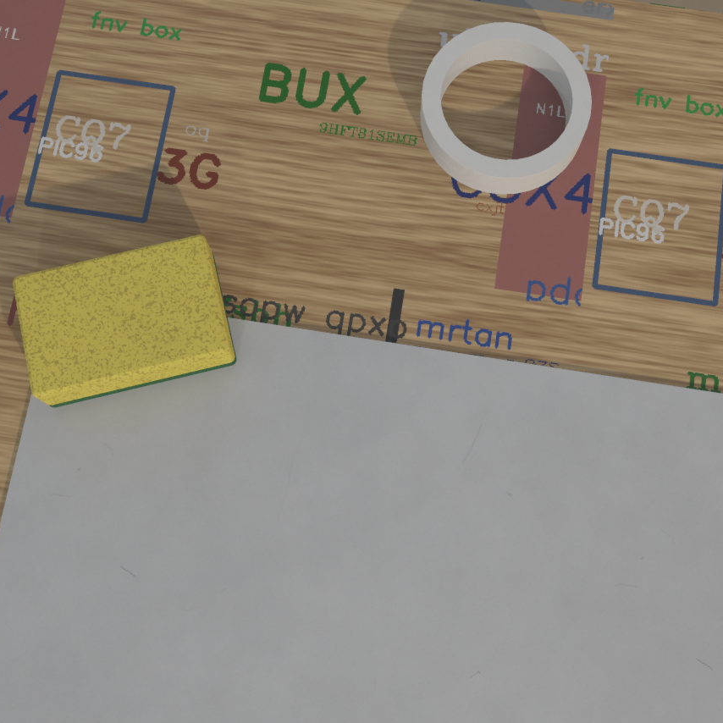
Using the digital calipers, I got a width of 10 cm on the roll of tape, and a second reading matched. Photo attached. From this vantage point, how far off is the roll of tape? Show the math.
True size ≈ 10.0 cm, as given
Edge pixels: (421, 107), (590, 107)
Apparent size = 590 − 421 = 169 px
Focal length ≈ 1040 px
Distance = focal length × true size ÷ apparent size = 1040 × 10.0 ÷ 169 = 61.5 cm
